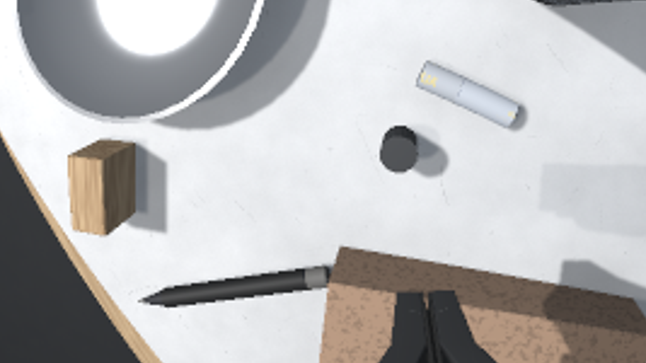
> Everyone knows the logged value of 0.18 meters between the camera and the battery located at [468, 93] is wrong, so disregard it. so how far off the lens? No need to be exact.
Approximately 0.24 meters.
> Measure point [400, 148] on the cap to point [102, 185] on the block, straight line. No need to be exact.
0.15 meters
